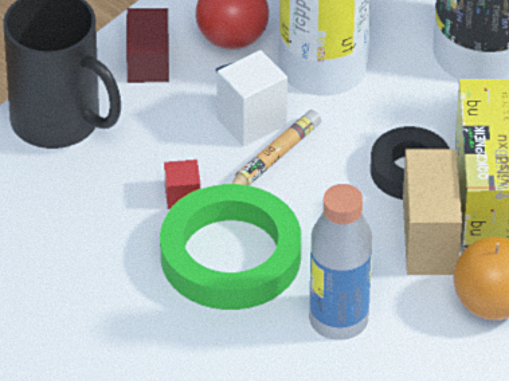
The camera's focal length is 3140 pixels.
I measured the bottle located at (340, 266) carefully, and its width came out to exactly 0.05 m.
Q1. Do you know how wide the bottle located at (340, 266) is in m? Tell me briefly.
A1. In reality, the bottle located at (340, 266) is 0.05 m wide.

